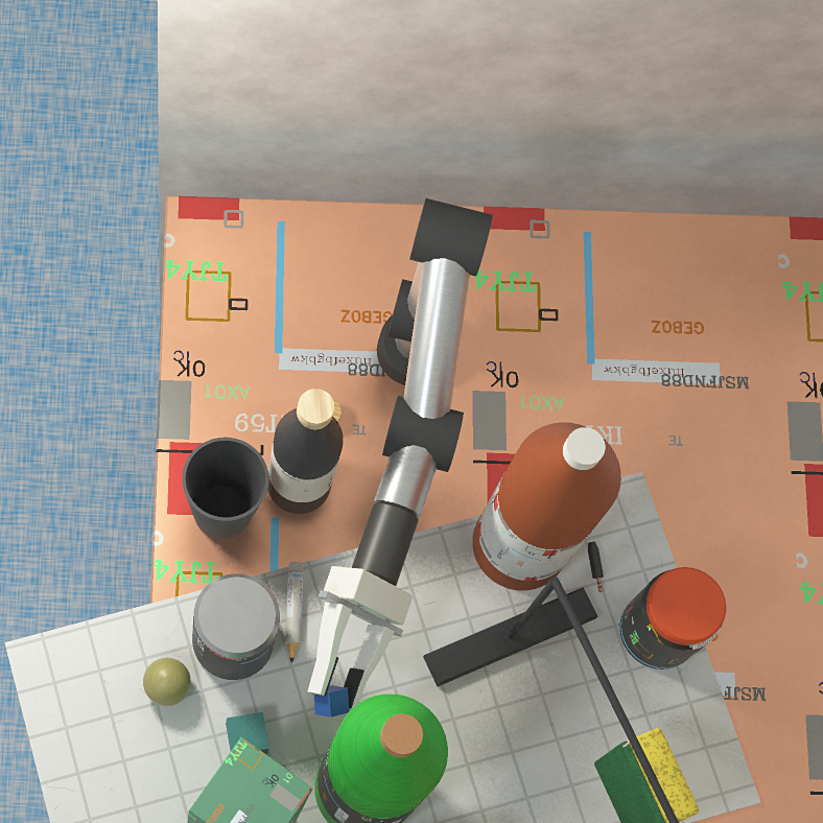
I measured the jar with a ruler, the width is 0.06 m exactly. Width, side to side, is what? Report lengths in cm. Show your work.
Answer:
Actual span ≈ 6.0 cm (your figure)
No estimate is needed, so the answer is 6.0 cm.
